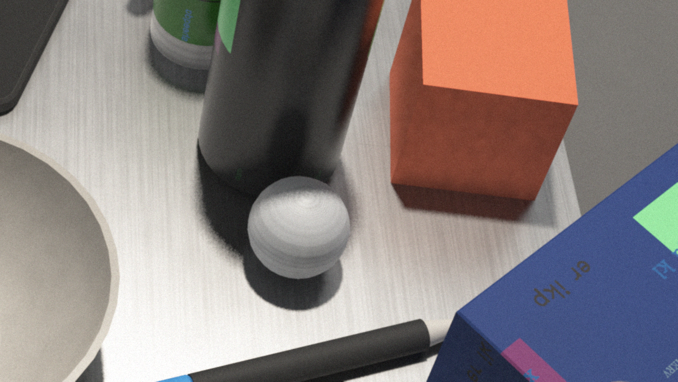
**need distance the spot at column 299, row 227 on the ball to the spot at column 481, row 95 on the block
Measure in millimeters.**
91 millimetres

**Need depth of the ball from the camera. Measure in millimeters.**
595 millimetres

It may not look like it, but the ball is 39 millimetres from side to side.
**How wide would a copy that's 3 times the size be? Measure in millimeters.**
117 millimetres

